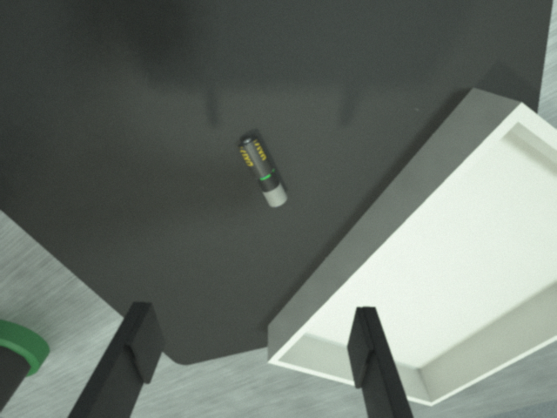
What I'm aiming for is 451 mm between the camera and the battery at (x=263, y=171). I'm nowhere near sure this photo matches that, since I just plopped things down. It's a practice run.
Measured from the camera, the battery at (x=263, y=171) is 183 mm away.
